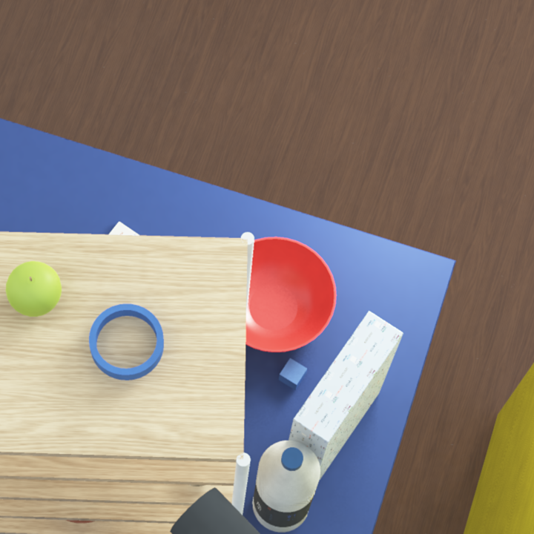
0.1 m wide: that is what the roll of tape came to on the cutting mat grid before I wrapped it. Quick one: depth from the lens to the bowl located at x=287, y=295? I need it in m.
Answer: roughly 2.8 m
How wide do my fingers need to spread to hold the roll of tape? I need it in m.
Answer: 0.1 m
